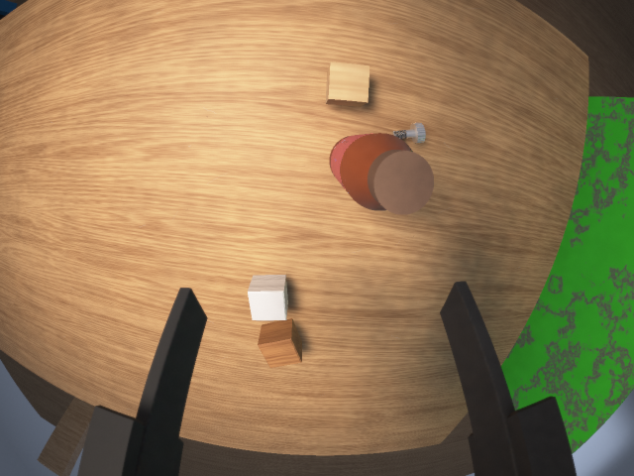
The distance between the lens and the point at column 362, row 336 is 12.2 inches.
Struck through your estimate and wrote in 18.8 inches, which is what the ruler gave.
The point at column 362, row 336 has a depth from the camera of 18.8 inches.
